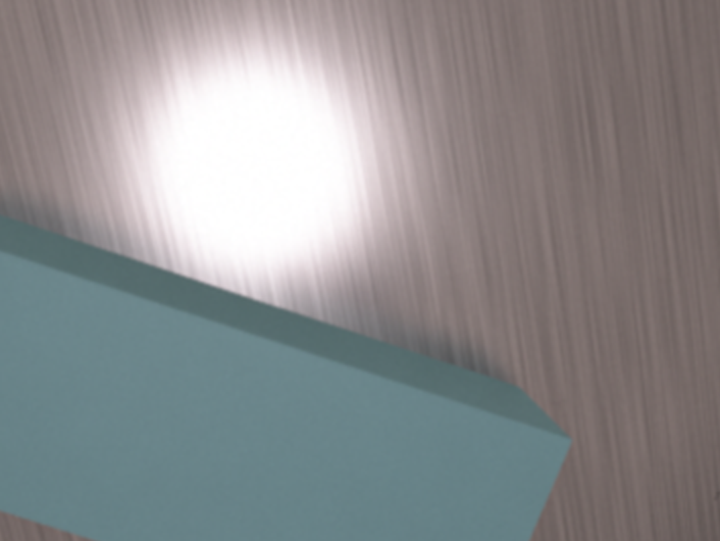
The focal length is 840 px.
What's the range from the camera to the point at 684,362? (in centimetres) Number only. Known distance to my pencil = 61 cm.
16
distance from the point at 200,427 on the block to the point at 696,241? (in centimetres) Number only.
9.2
